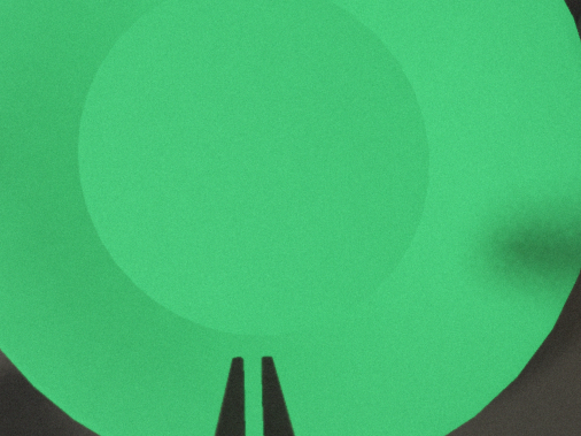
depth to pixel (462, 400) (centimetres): 19
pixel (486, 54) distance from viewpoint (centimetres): 17
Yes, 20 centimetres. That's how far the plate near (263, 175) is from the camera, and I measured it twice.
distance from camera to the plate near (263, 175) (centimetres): 20
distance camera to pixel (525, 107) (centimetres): 17
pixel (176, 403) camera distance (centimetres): 21
